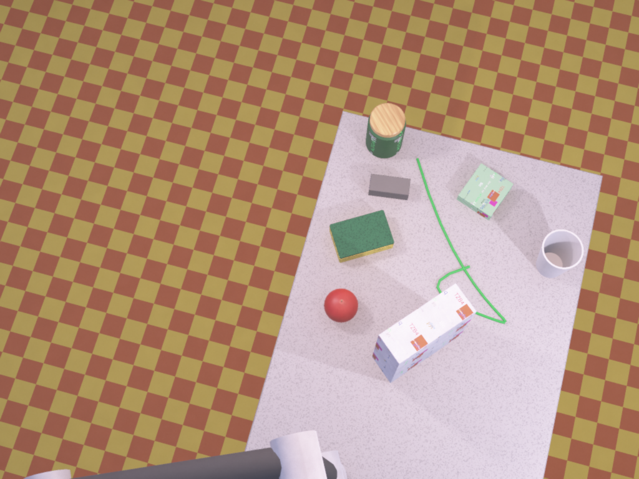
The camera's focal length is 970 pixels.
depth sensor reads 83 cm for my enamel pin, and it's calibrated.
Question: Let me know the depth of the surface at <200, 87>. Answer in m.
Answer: 2.79 m.

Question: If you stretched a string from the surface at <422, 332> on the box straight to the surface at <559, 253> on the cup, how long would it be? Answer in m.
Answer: 0.4 m.

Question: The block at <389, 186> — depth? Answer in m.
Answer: 1.95 m.

